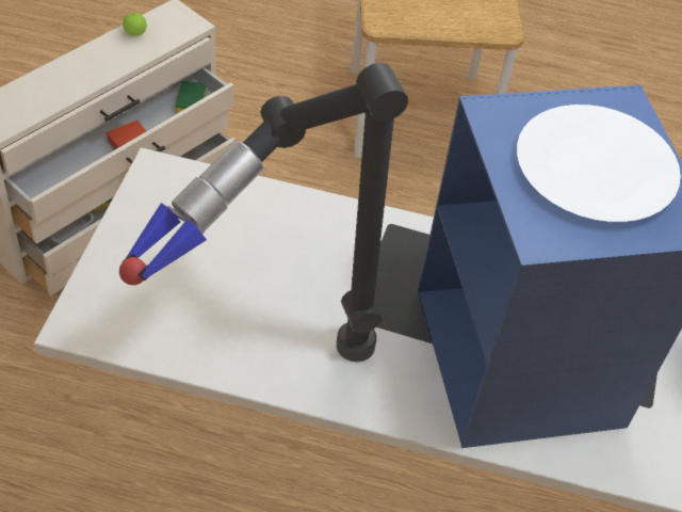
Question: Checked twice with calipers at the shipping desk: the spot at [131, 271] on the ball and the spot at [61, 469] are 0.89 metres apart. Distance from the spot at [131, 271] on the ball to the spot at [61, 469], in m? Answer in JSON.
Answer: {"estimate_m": 0.89}

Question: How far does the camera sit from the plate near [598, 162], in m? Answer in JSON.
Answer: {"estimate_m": 1.22}

